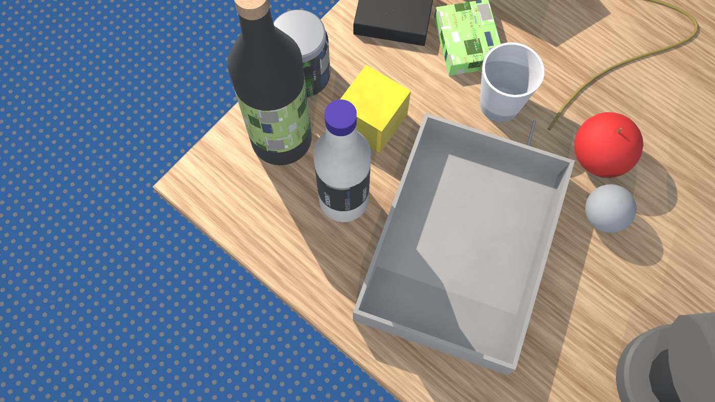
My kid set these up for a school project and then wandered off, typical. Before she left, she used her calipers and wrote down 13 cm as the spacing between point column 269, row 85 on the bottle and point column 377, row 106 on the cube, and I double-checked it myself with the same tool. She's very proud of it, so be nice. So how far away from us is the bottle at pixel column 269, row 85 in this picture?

55.7 cm

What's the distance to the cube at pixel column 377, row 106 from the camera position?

65.9 cm

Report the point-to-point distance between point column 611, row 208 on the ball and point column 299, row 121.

26.7 cm

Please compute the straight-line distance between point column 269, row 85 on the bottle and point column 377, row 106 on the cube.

13 cm

